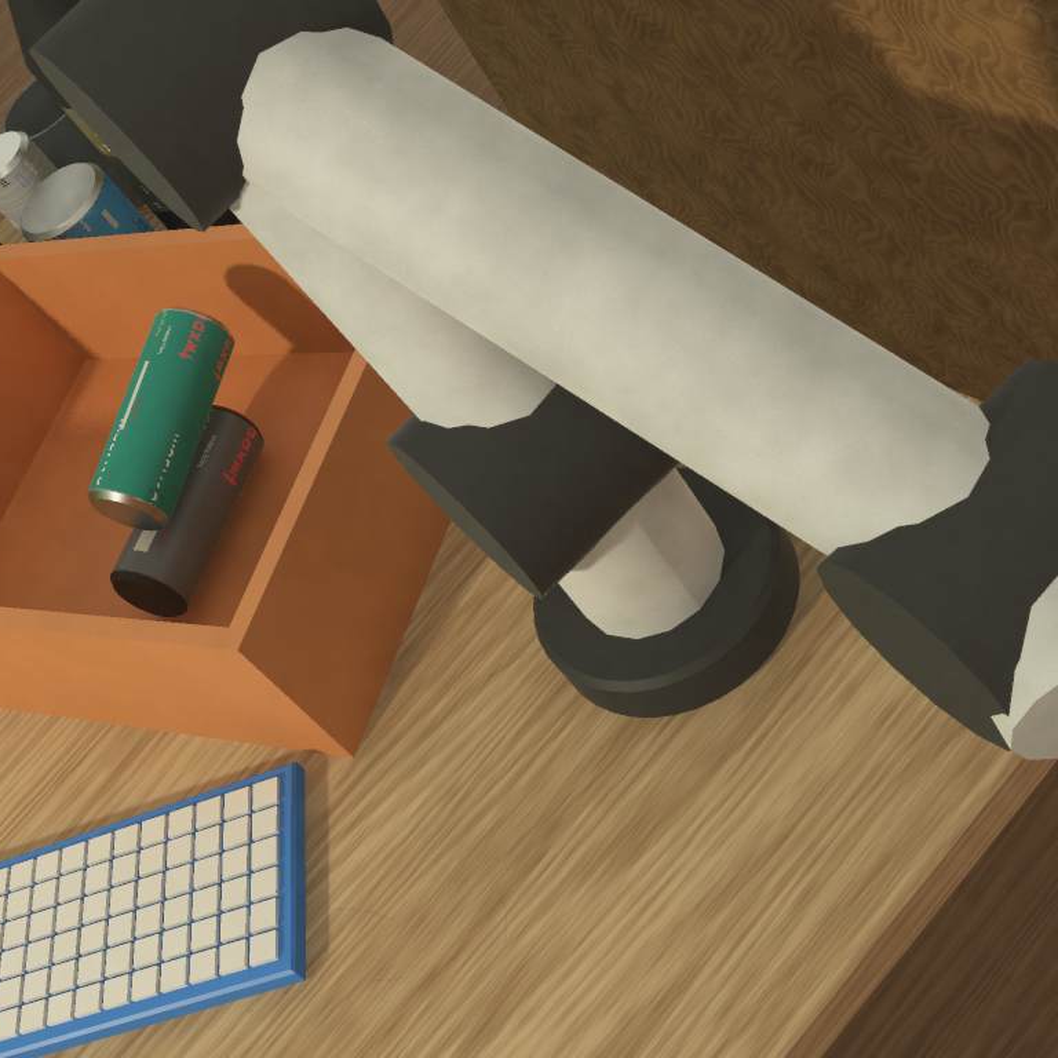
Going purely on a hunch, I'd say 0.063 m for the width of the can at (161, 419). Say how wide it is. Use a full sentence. The can at (161, 419) measures 0.051 m across.
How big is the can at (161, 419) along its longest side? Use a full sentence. Along its longest axis, the can at (161, 419) measures 0.141 m.
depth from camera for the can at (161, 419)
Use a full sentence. Along the camera's viewing axis, the can at (161, 419) is 1.147 m out.
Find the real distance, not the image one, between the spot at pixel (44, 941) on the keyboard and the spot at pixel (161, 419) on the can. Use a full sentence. The segment joining the spot at pixel (44, 941) on the keyboard and the spot at pixel (161, 419) on the can has a length of 0.316 m.
